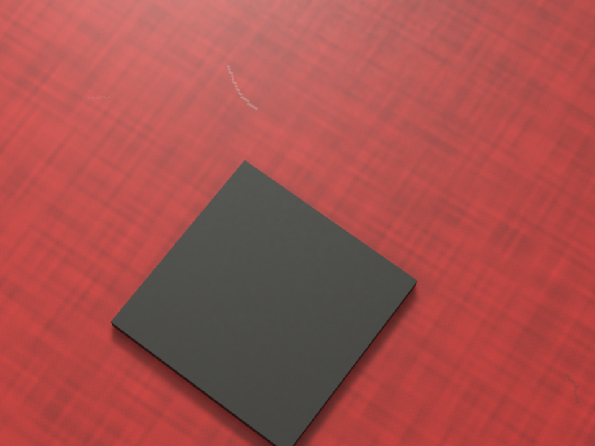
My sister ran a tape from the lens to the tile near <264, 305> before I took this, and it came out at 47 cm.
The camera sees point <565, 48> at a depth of 51.1 cm.
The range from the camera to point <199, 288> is 47.2 cm.
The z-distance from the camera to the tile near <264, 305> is 47 cm.
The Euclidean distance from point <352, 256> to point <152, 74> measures 9.9 cm.
